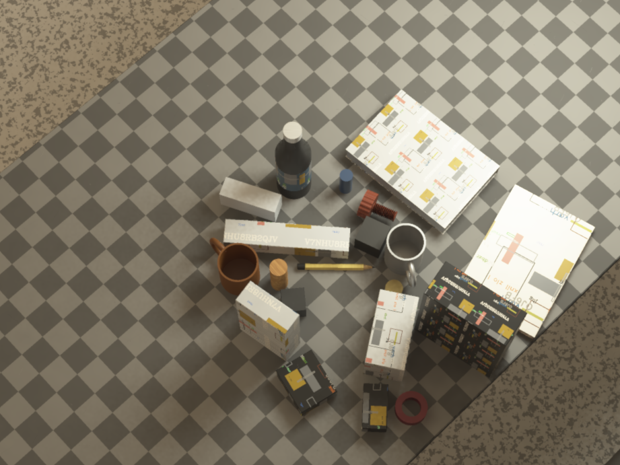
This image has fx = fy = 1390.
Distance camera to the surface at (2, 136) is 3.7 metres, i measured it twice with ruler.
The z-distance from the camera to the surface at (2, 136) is 3.7 metres.
